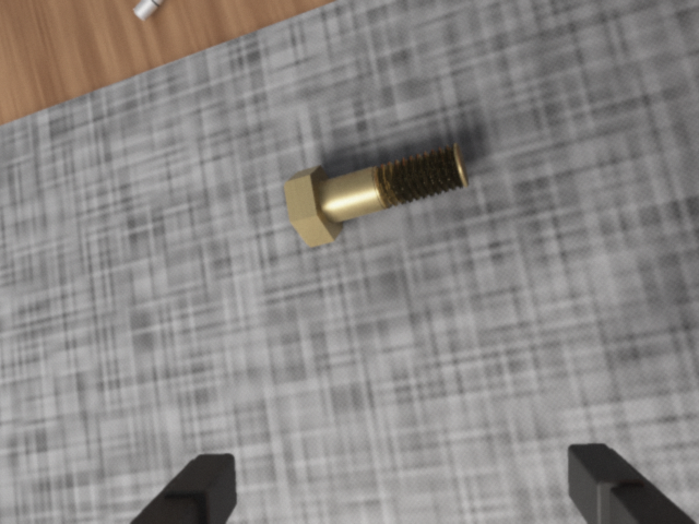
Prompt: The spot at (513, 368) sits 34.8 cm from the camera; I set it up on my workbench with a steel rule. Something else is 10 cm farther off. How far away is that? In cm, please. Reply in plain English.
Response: It works out to 44.8 cm.

